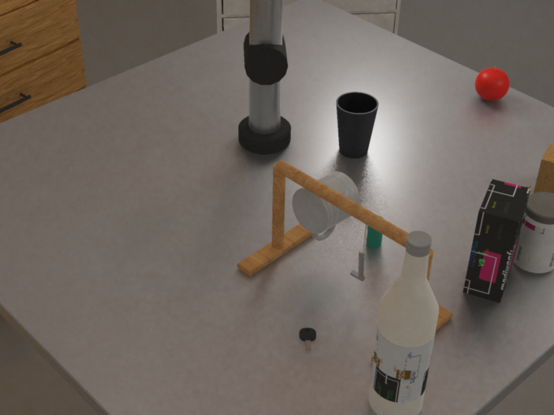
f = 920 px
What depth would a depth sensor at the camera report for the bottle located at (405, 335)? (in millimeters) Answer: 1165
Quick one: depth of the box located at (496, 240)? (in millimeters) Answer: 1391
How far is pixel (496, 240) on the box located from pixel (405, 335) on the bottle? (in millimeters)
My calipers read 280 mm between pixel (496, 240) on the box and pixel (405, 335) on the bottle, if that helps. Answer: 280
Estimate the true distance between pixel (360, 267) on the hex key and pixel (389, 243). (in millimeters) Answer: 169
